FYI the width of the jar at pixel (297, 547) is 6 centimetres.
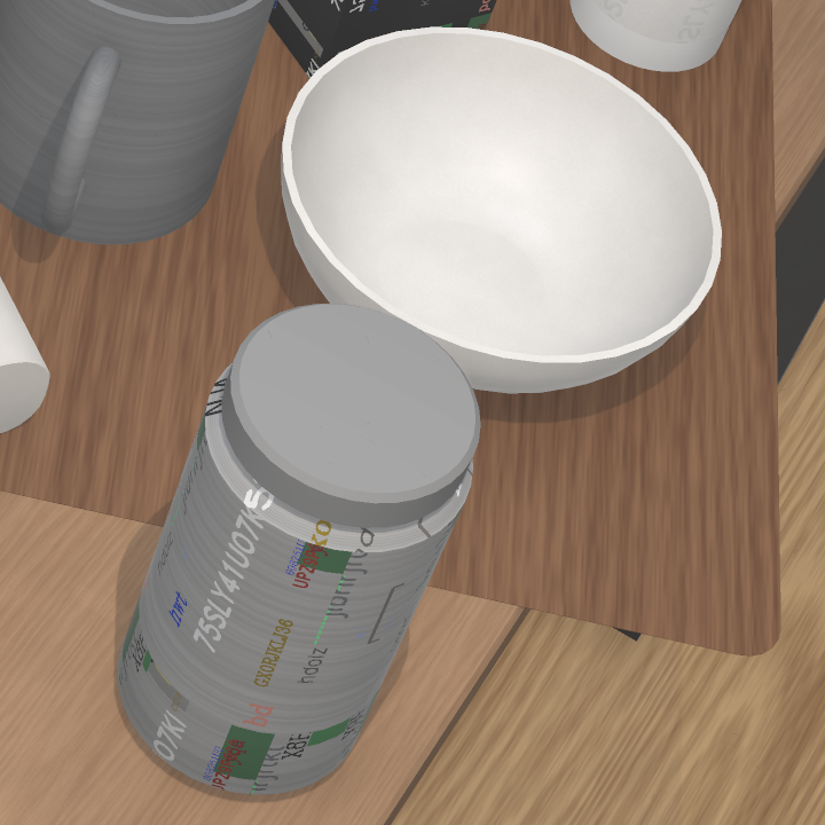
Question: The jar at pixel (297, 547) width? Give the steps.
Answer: Physical size = 6.0 cm (as stated)
No estimate is needed, so the answer is 6.0 cm.
